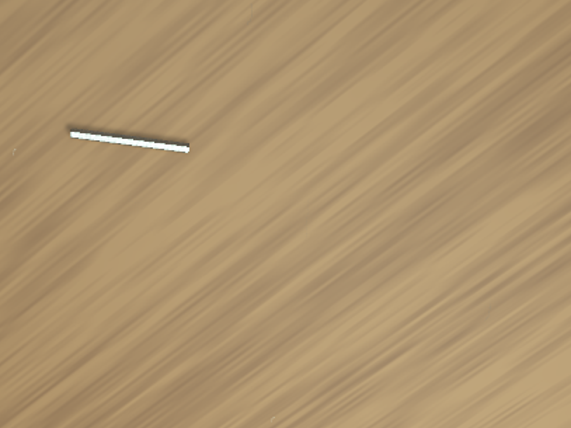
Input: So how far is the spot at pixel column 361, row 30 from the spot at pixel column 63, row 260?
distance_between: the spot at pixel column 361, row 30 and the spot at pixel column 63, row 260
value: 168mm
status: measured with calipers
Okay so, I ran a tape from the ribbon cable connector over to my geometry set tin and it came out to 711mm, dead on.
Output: I get 168mm.
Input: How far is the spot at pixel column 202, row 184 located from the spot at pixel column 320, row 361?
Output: It comes to 111mm.
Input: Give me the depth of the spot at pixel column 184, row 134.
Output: It's 352mm away.
